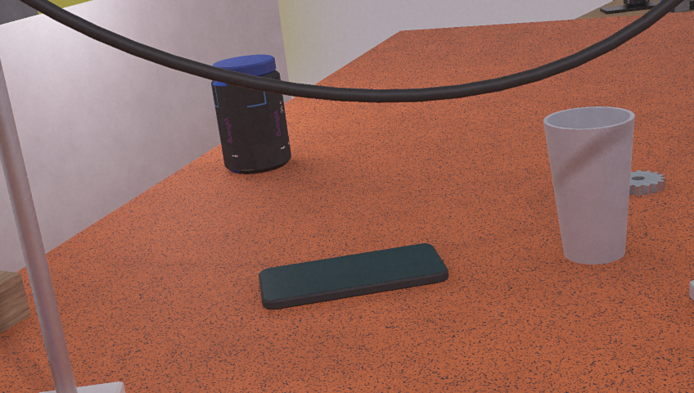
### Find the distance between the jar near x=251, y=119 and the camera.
1077 mm

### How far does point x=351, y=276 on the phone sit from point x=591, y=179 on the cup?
198 mm

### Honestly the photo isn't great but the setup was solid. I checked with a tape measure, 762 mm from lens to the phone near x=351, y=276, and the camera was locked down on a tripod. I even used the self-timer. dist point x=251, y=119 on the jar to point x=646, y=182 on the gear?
432 mm

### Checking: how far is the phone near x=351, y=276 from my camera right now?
762 mm

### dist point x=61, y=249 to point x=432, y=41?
1039 mm

